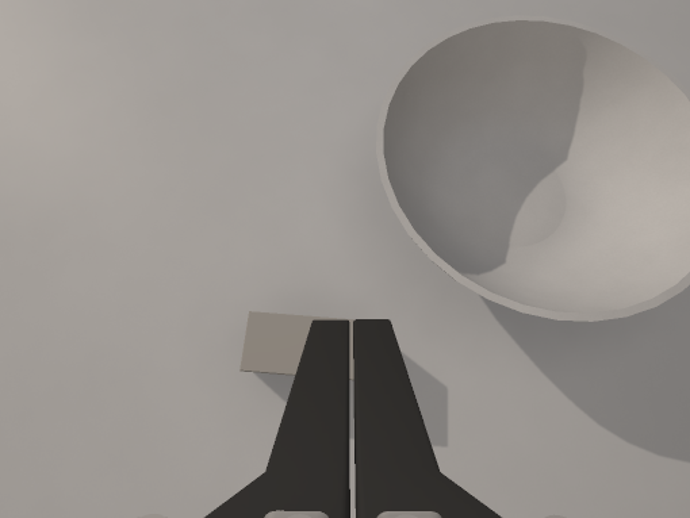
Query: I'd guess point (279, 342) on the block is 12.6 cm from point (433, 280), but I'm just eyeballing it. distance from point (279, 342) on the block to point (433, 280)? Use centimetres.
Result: 8 cm.
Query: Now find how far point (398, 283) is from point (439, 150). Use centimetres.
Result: 7.3 cm.
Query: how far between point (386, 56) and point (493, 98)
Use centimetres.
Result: 7 cm.
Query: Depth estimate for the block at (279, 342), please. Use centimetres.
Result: 15.1 cm.
